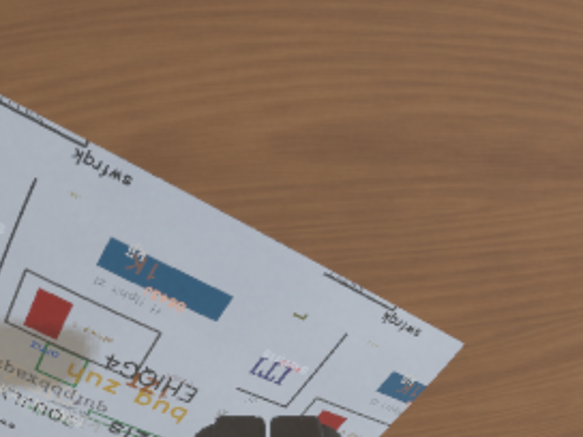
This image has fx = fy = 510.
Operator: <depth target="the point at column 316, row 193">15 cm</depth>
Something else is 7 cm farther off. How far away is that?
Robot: 22 cm.
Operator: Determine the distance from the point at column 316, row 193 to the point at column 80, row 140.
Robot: 7 cm.
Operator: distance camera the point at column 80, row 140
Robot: 13.1 cm.
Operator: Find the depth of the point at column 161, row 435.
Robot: 17.7 cm.
